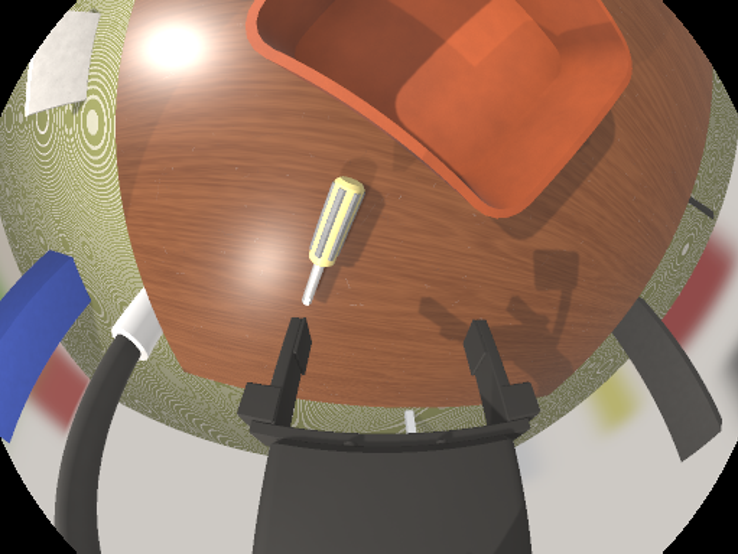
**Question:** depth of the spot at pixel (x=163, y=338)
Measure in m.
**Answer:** ~1.385m

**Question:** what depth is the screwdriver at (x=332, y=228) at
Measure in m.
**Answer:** ~0.187m

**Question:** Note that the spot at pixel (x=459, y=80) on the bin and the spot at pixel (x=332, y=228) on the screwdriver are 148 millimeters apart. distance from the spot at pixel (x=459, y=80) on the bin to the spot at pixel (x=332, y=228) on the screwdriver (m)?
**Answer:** 0.148m

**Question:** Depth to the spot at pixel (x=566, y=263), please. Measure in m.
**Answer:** ~0.234m

